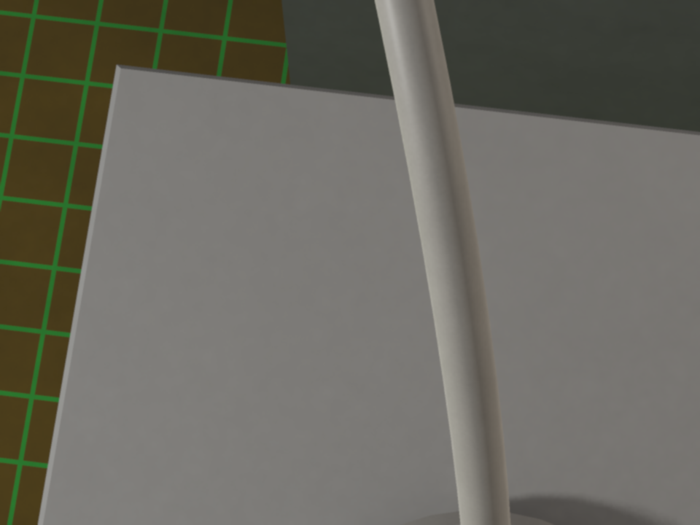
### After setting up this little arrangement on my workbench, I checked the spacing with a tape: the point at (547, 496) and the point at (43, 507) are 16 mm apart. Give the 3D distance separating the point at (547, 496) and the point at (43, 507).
I think there's been a mix-up: it looks like 16.1 cm, not 16 mm.

